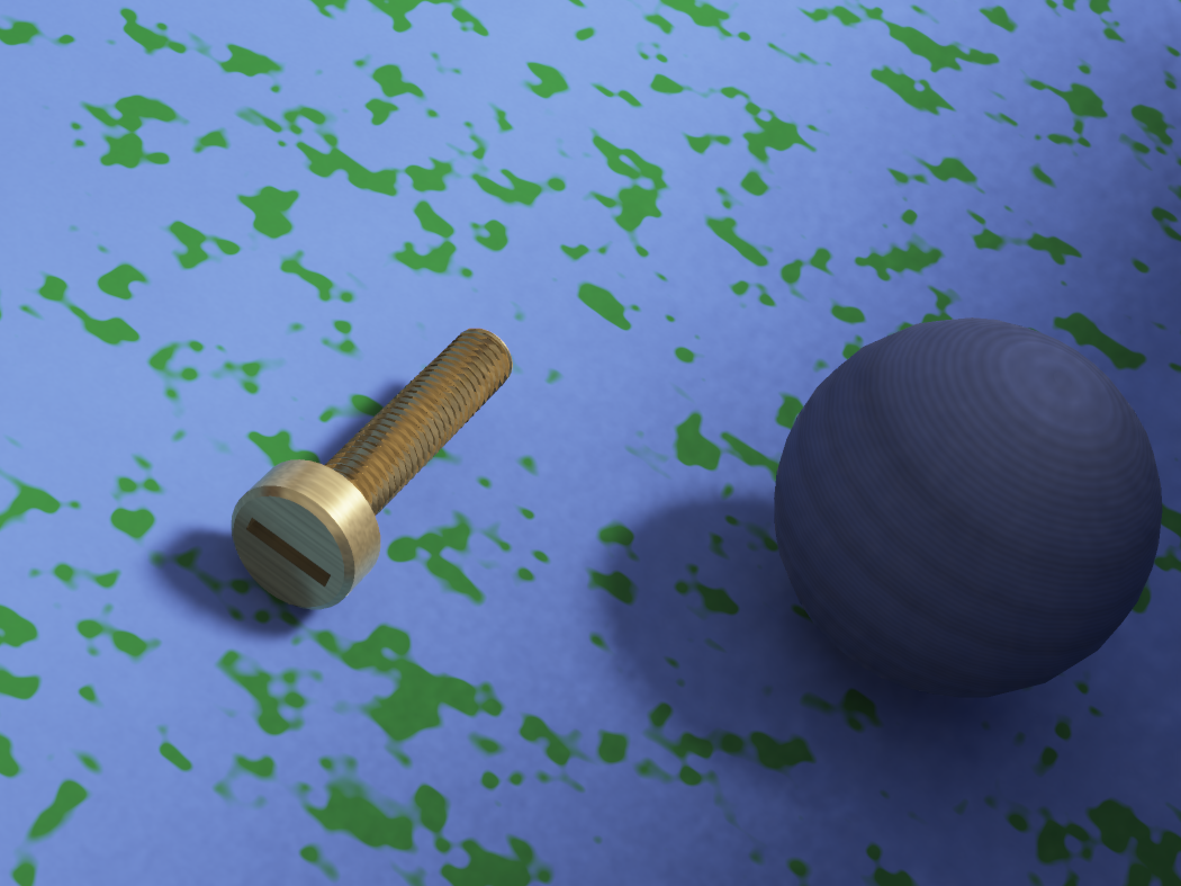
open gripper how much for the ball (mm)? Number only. 42
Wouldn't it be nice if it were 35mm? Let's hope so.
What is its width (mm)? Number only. 42
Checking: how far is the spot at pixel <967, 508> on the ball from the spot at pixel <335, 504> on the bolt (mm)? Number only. 67
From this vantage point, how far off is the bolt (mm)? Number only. 265
